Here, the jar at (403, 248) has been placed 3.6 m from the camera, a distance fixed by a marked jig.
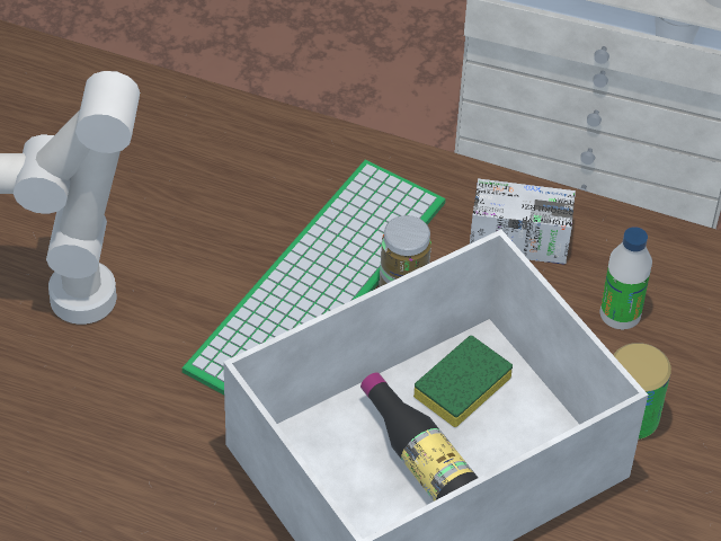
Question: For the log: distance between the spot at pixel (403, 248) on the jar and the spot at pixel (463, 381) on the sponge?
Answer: approximately 0.25 m

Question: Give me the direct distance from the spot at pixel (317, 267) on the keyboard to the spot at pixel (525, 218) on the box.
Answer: approximately 0.38 m

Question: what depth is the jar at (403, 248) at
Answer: 3.6 m

